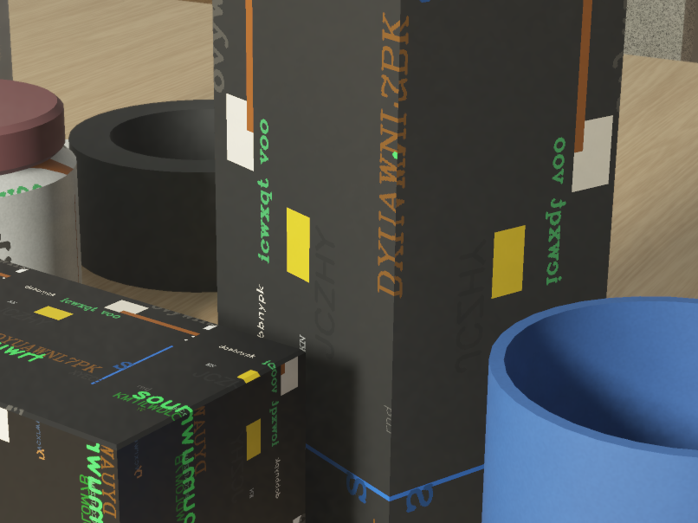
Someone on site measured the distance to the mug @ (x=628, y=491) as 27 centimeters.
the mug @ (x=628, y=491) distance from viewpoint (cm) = 27
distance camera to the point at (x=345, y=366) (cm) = 36.5
